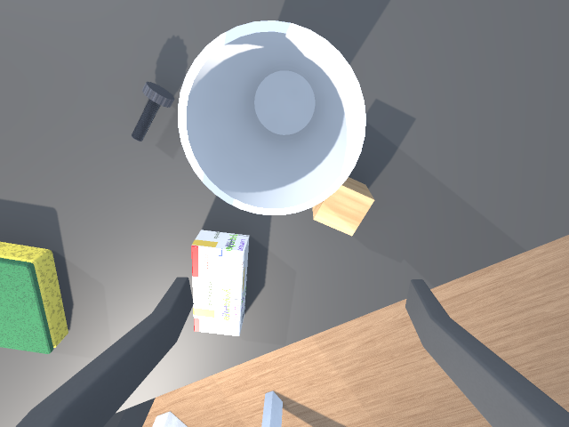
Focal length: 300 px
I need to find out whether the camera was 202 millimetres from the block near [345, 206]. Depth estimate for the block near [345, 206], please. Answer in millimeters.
Measured from the camera, the block near [345, 206] is 205 millimetres away.

